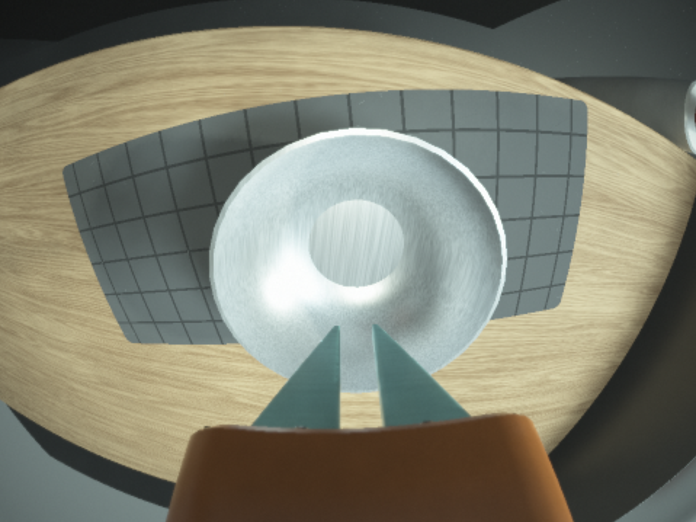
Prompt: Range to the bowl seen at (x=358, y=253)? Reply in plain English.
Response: Seen from the camera, the bowl seen at (x=358, y=253) lies at a depth of 10 inches.

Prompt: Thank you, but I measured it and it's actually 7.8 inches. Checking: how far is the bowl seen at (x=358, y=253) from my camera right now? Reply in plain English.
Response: Relative to the camera, the bowl seen at (x=358, y=253) sits at a depth of 7.8 inches.

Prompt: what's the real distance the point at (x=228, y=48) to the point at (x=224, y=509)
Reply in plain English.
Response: The distance from the point at (x=228, y=48) to the point at (x=224, y=509) is 7.9 inches.

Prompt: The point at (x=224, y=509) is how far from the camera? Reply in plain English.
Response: The depth of the point at (x=224, y=509) is 1.5 inches.

